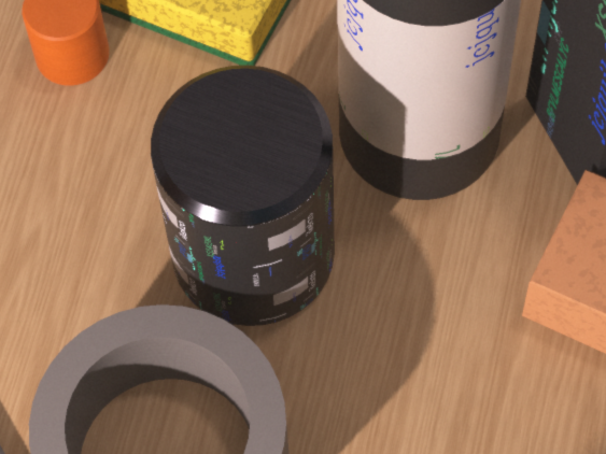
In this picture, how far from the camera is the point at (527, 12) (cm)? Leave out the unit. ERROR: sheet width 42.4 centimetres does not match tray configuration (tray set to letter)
88.4
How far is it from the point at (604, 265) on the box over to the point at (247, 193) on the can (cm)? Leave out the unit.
16.6
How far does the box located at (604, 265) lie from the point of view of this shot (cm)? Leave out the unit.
78.2
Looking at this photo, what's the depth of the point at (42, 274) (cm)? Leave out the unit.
82.8
